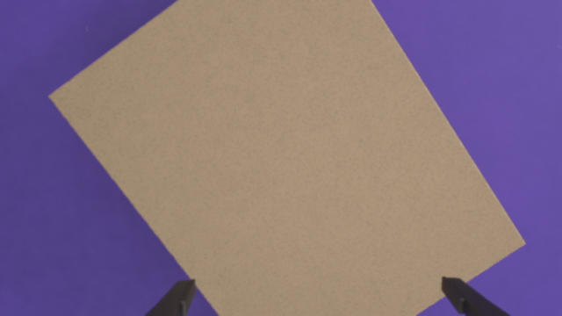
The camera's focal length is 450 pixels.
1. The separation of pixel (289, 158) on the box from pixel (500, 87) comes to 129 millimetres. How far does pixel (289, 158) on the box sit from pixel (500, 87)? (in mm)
129 millimetres
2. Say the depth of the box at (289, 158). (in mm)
187 millimetres
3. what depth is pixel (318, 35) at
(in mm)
180 millimetres
